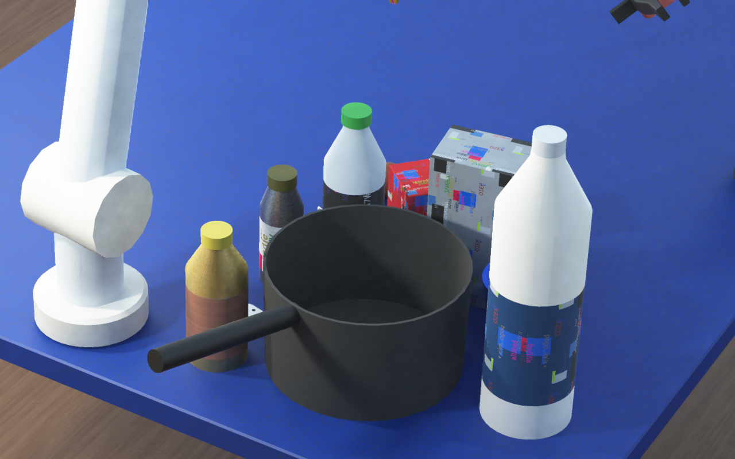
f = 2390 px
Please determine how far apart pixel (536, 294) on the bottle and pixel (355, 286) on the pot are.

0.3 m

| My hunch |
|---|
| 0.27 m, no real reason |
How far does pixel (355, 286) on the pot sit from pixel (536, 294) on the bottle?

0.3 m

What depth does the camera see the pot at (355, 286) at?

2.4 m

